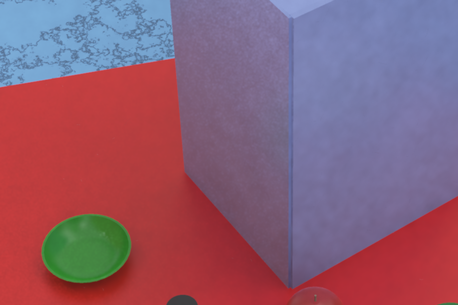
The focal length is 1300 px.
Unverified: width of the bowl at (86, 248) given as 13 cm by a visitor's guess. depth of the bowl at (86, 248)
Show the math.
True size ≈ 11.0 cm
Edge pixels: (42, 248), (130, 248)
Size in pixels = 130 − 42 = 88 px
Depth = focal length × true size ÷ size in pixels = 1300 × 11.0 ÷ 88 = 162.5 cm
